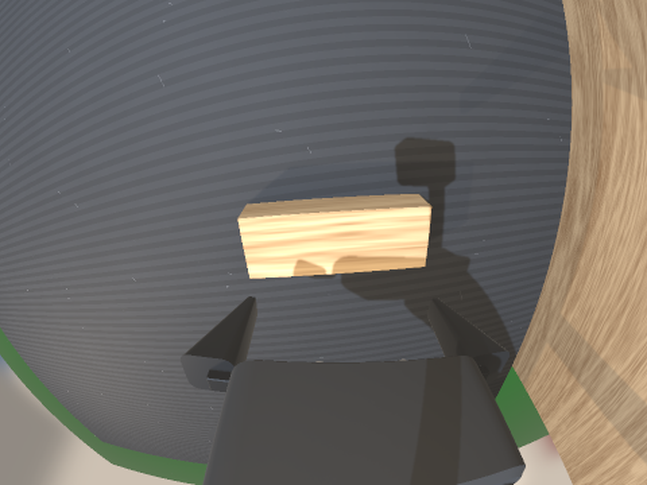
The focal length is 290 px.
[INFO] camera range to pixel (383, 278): 0.301 m
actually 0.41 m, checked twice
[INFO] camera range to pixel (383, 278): 0.41 m
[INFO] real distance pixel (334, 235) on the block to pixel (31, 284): 0.666 m
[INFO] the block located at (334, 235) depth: 0.323 m
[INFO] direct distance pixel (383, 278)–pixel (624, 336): 0.686 m
